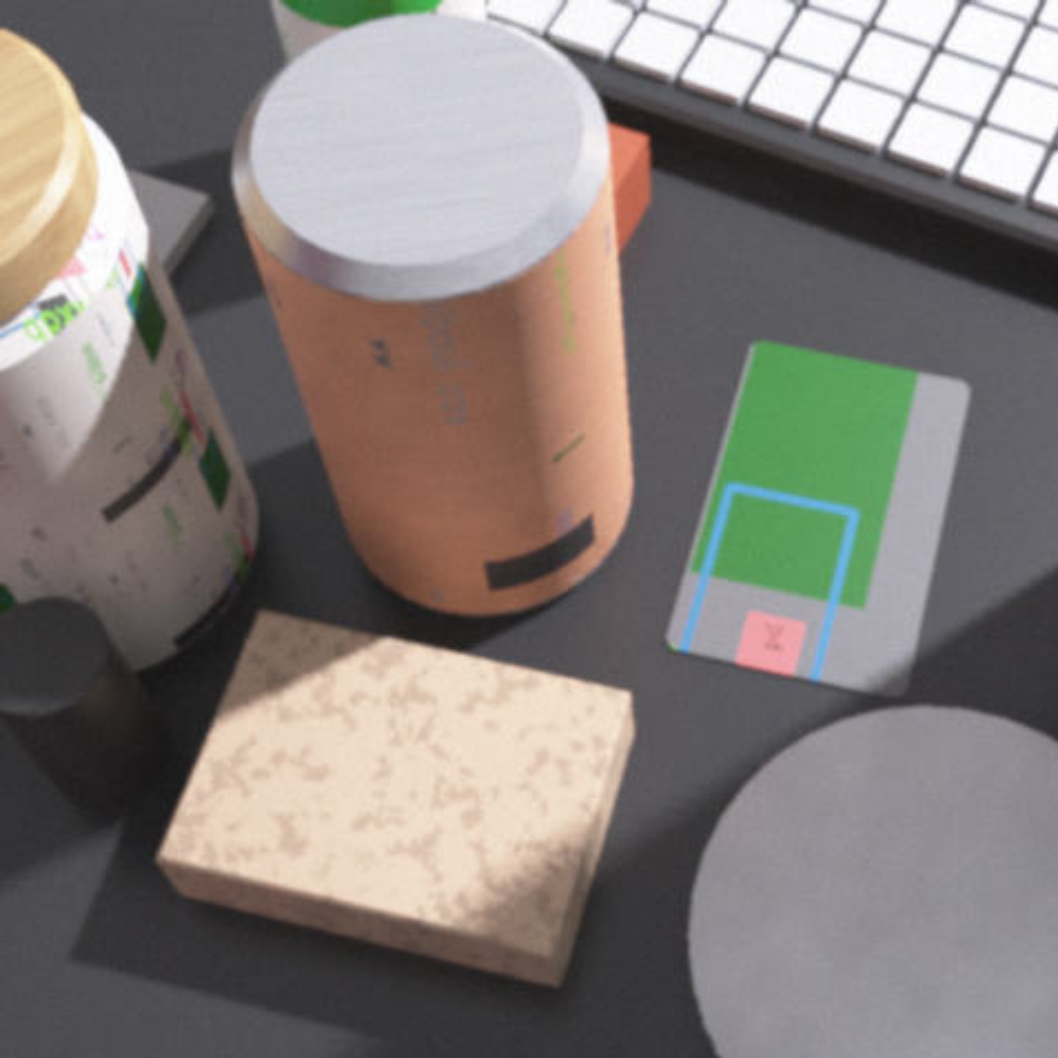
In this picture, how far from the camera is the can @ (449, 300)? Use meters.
0.31 metres

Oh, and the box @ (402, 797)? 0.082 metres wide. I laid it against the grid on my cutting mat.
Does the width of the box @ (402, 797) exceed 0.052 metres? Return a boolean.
true

